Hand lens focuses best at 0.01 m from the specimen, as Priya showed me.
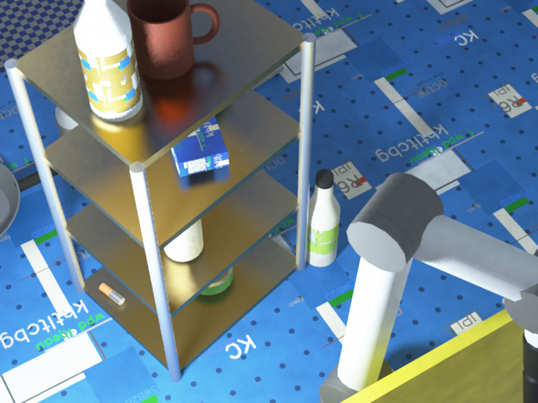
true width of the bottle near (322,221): 0.05 m
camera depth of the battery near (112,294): 1.75 m
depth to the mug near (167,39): 1.25 m
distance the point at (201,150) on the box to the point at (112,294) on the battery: 0.43 m
